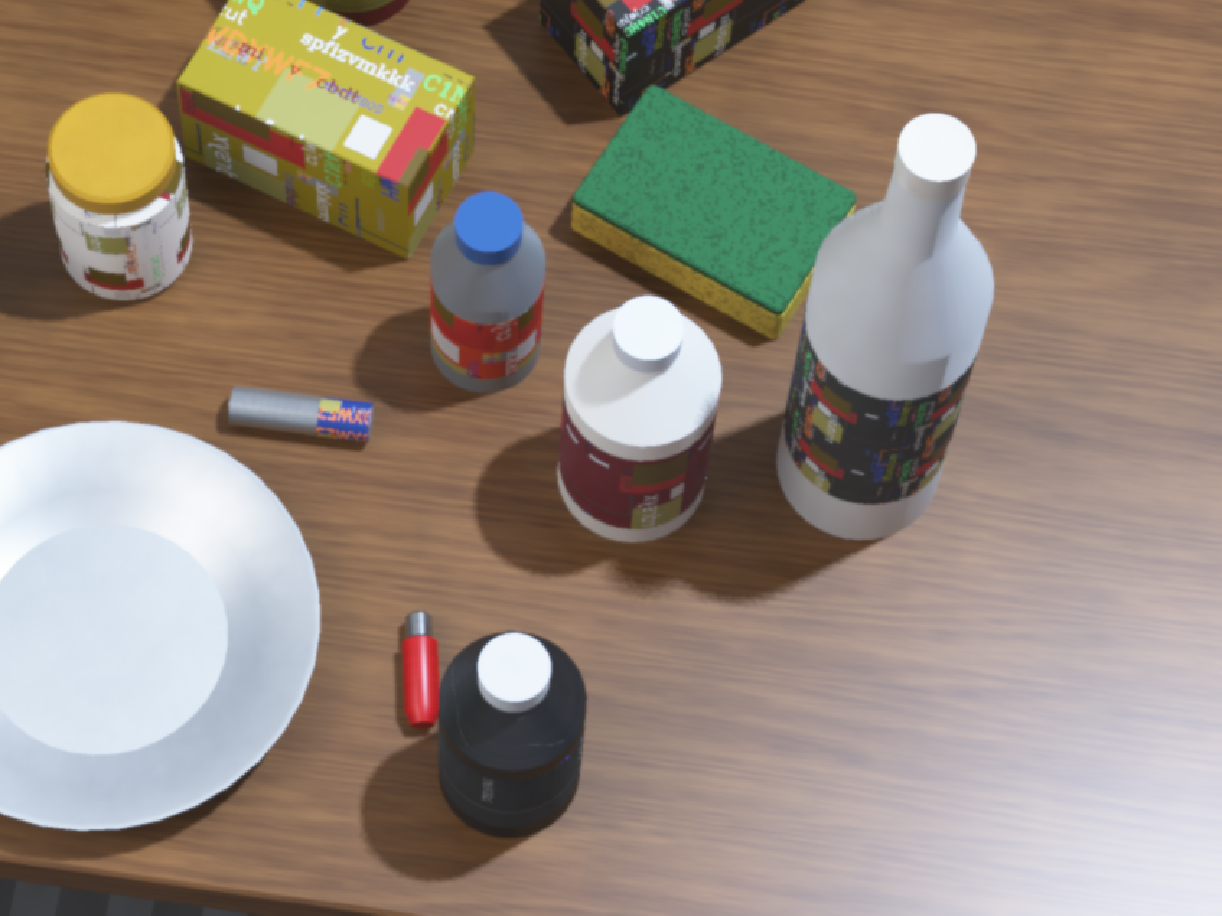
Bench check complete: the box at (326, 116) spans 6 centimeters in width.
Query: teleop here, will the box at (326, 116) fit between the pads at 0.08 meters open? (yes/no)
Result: yes
